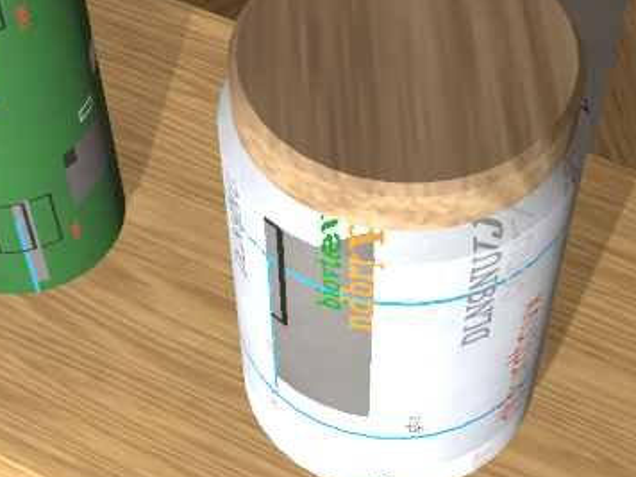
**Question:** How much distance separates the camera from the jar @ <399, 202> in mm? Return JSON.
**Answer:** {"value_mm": 283}

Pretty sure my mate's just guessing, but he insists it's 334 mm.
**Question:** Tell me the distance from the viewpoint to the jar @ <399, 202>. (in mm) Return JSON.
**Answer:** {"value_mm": 283}

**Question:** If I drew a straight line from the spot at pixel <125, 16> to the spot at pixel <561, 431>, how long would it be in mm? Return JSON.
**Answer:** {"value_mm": 211}

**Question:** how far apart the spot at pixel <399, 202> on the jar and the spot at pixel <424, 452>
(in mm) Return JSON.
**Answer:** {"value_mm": 100}

